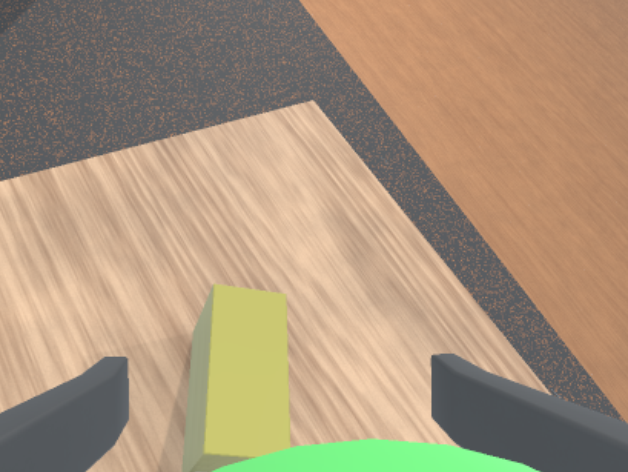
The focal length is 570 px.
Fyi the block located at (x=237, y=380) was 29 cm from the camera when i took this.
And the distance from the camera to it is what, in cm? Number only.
29
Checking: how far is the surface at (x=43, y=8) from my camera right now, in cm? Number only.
49
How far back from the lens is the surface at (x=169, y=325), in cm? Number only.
36
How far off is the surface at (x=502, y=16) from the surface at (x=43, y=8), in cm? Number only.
276
